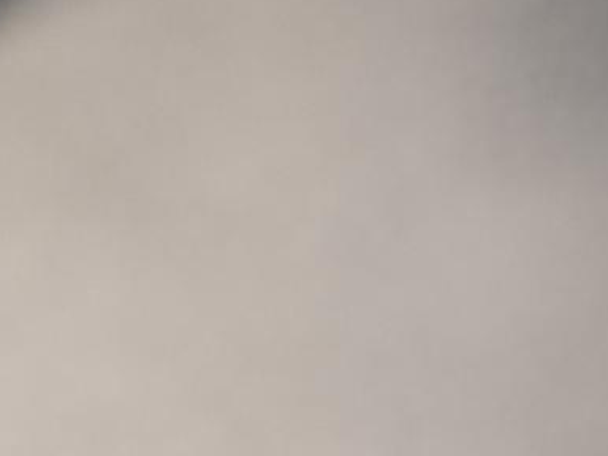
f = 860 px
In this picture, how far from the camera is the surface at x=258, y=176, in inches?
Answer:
11.6 inches
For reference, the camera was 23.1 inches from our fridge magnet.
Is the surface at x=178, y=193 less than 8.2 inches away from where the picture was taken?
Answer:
no
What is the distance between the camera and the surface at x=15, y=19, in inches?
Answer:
10.3 inches
